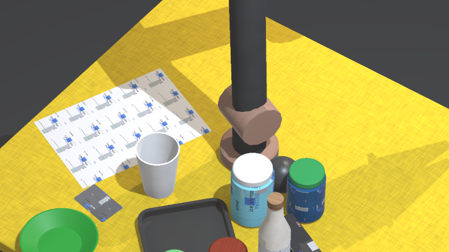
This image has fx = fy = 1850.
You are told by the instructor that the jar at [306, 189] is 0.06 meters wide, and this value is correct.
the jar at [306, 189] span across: 0.06 meters
